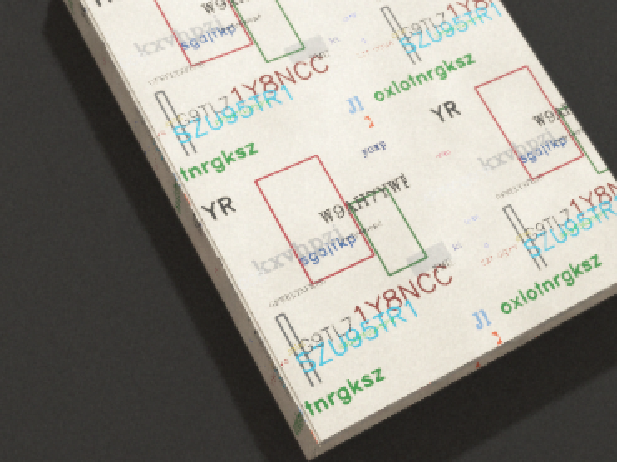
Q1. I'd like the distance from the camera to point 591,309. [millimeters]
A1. about 347 mm

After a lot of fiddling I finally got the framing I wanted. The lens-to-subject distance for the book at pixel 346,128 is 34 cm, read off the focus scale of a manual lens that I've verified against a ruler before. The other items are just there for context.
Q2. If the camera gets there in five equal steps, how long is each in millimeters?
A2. 68 mm

